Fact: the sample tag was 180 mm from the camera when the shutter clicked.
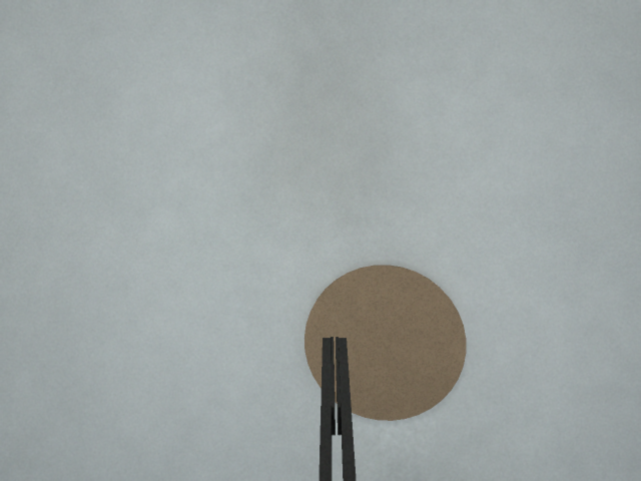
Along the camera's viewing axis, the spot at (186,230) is 237 mm out.
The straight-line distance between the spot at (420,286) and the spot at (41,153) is 255 mm.
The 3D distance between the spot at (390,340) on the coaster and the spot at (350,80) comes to 154 mm.
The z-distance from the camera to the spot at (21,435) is 268 mm.
